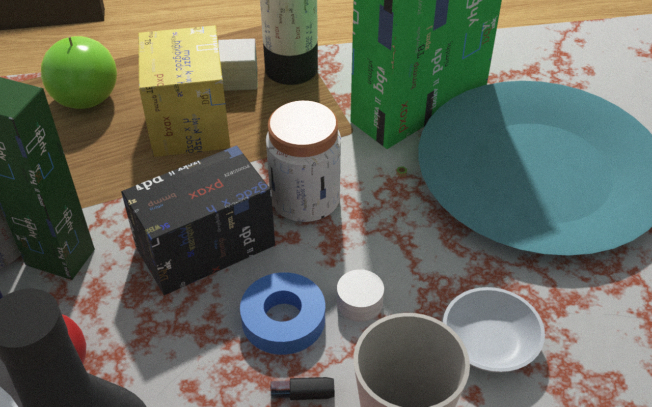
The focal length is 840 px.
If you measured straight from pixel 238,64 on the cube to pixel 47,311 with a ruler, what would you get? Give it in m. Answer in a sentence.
That's roughly 0.575 m.
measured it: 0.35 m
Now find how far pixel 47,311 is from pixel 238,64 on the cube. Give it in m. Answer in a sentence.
It comes to 0.35 m.
